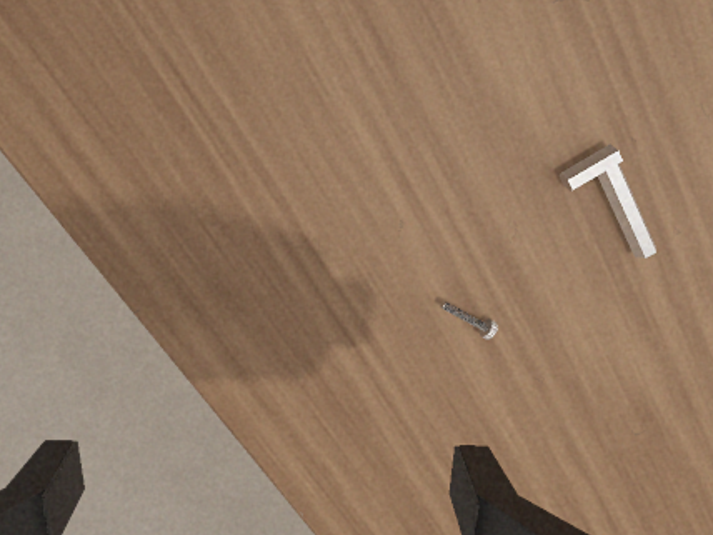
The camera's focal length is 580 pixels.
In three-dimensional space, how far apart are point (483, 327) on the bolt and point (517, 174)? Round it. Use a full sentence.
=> Measured in 3D, the distance from point (483, 327) on the bolt to point (517, 174) is 2 inches.
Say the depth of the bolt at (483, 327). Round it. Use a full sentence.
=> The bolt at (483, 327) is at a depth of 8 inches.
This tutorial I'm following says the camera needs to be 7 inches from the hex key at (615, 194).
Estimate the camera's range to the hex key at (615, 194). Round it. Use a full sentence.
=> The camera sees the hex key at (615, 194) at a depth of 8 inches.
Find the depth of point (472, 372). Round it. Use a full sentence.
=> Relative to the camera, point (472, 372) sits at a depth of 9 inches.
